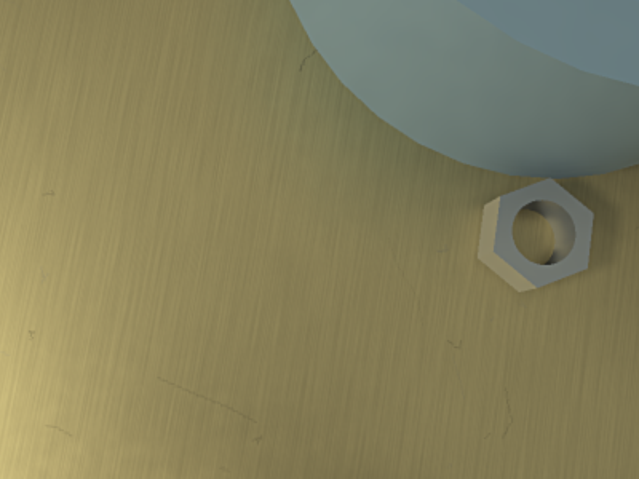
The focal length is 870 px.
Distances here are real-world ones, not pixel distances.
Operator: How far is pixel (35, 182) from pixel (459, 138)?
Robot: Roughly 6.9 centimeters.
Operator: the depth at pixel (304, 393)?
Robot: Roughly 14.3 centimeters.
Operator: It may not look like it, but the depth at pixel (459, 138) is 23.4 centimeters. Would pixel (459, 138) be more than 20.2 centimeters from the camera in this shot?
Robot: Yes.
